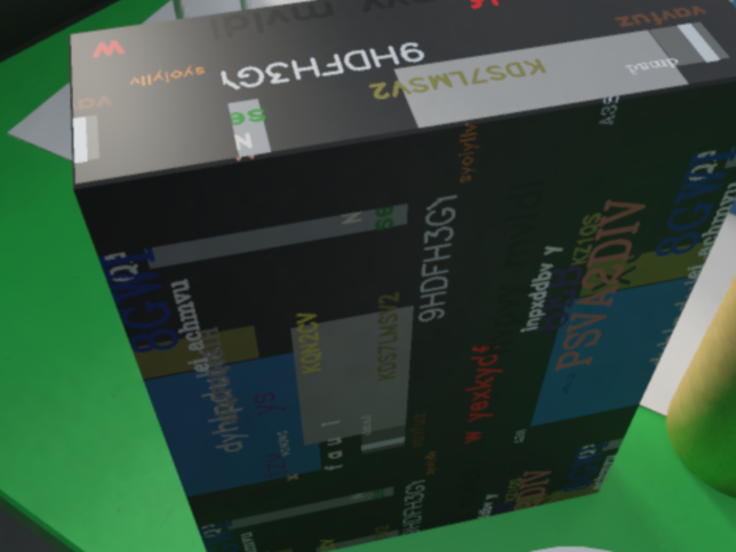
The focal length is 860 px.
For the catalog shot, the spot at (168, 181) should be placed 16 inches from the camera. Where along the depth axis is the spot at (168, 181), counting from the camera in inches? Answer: 7.3 inches, roughly.
